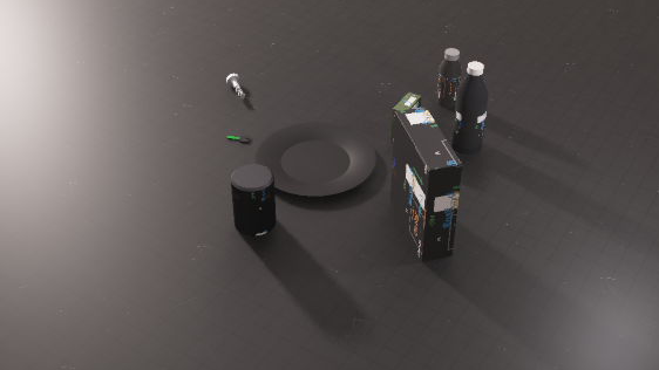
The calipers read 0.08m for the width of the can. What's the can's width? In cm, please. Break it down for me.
Actual size = 8.0 cm (as stated)
No estimate is needed, so the answer is 8.0 cm.
